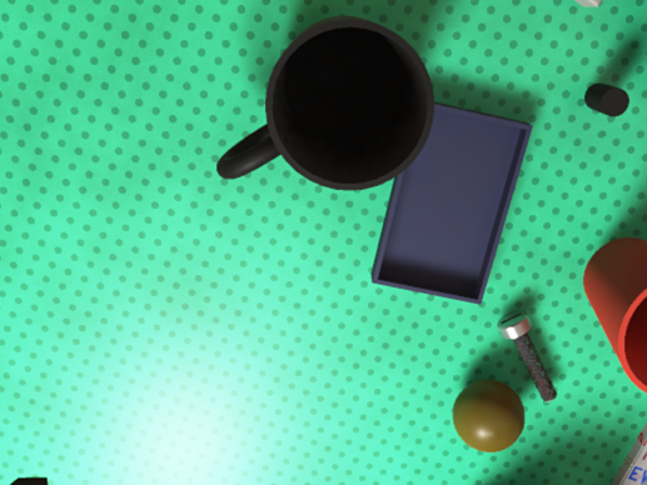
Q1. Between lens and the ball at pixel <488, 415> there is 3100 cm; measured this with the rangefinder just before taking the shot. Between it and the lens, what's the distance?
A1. I think there's been a mix-up: it looks like 44.8 cm, not 3100 cm.

